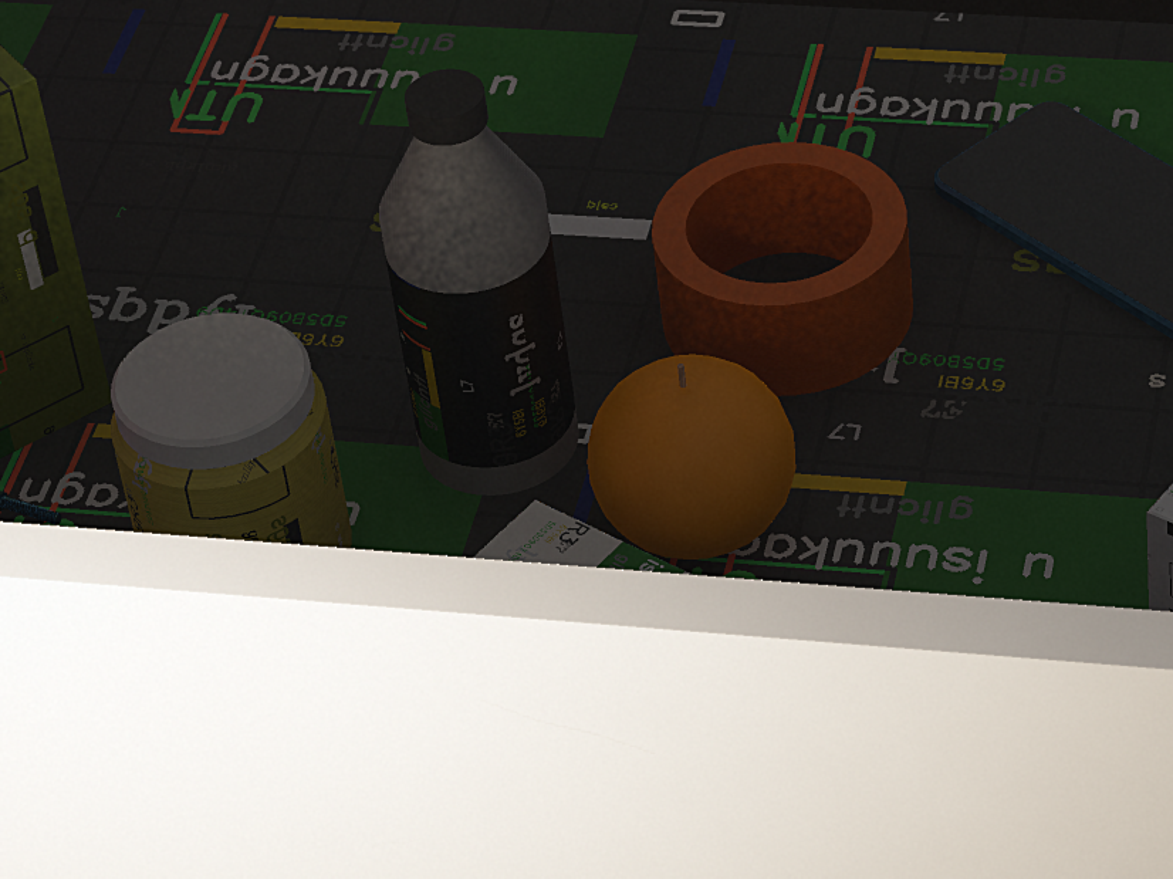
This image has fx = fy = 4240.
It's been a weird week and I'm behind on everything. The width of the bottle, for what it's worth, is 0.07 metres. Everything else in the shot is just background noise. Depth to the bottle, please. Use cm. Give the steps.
Actual size = 7.0 cm, as given
Edges: (392, 295), (554, 268)
Apparent size = √((554 - 392)² + (295 - 268)²) = 164 px
Depth = focal length · actual size / apparent size = 4240 · 7.0 / 164 = 181.0 cm
